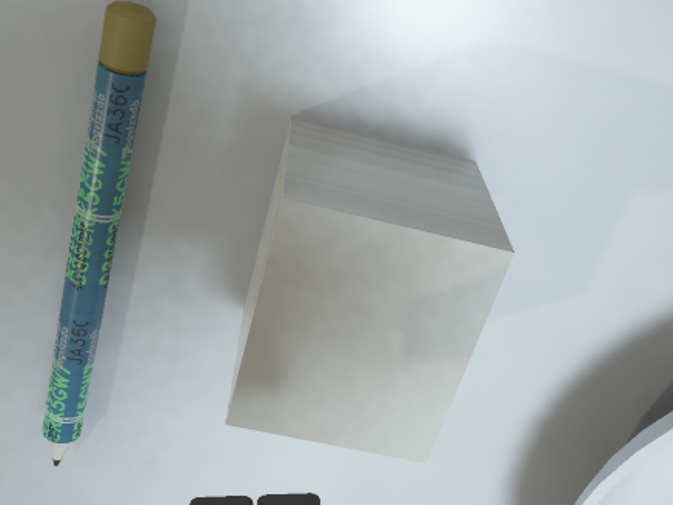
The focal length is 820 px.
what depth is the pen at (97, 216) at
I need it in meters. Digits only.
0.171
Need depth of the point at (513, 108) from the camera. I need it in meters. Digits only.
0.17
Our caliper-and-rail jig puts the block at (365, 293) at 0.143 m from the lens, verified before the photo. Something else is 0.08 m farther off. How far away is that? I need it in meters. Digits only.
0.223
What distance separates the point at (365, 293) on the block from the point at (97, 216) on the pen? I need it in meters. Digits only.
0.063
